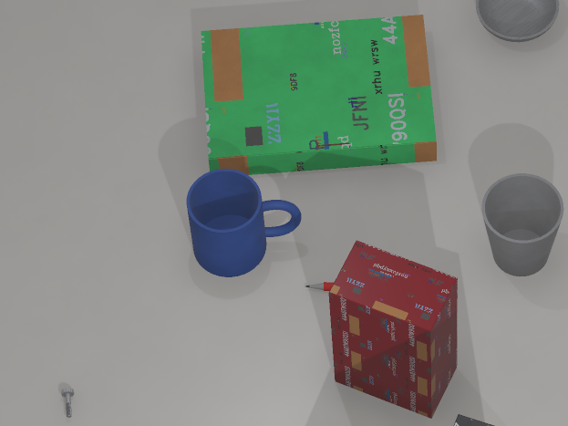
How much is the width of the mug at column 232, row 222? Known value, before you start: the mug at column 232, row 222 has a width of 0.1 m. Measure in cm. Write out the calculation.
Physical size ≈ 10.0 cm, as given
No estimate is needed, so the answer is 10.0 cm.
